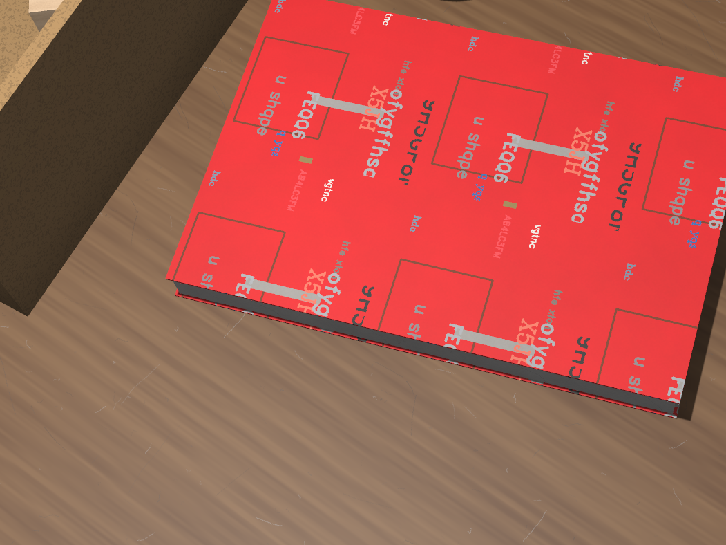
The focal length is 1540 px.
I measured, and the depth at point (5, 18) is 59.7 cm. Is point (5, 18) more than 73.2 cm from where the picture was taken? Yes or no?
no
